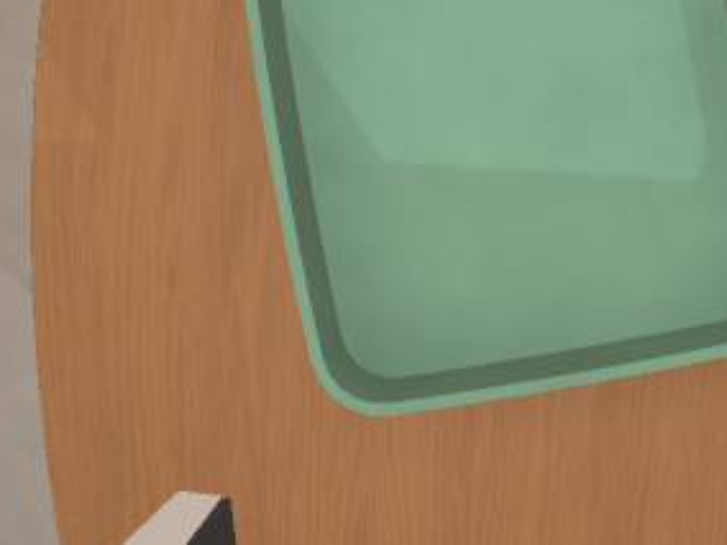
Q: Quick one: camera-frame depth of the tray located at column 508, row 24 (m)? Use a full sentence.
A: Seen from the camera, the tray located at column 508, row 24 lies at a depth of 0.297m.
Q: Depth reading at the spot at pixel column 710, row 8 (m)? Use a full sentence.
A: The spot at pixel column 710, row 8 has a depth from the camera of 0.279m.
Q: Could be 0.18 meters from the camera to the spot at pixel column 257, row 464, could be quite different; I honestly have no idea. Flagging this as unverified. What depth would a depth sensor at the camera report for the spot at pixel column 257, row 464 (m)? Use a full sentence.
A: The camera sees the spot at pixel column 257, row 464 at a depth of 0.352m.
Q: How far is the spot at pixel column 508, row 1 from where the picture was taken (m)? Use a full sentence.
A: Relative to the camera, the spot at pixel column 508, row 1 sits at a depth of 0.295m.
